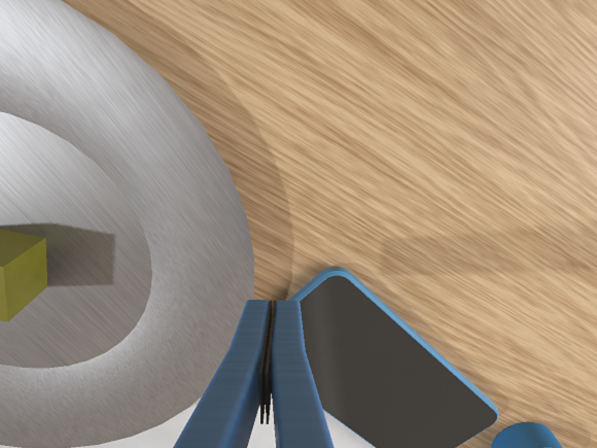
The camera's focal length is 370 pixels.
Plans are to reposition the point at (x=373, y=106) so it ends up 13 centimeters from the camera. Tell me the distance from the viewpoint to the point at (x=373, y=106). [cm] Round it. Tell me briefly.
I'd say 17 centimeters.
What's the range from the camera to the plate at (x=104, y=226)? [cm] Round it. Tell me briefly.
Maybe 19 centimeters.
